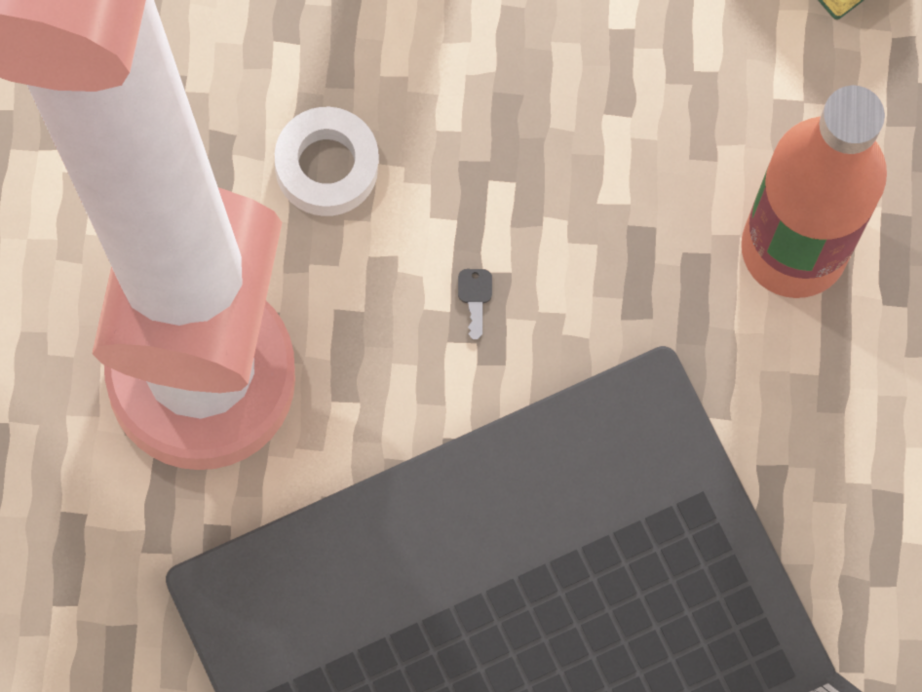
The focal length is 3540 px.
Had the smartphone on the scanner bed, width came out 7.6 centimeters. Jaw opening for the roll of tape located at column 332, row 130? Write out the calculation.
Depth ≈ 195.5 cm
Edges: (275, 161), (377, 161)
Span in pixels = 377 - 275 = 102 px
Actual span = depth × span in pixels / focal length = 195.5 × 102 / 3540 = 5.6 cm
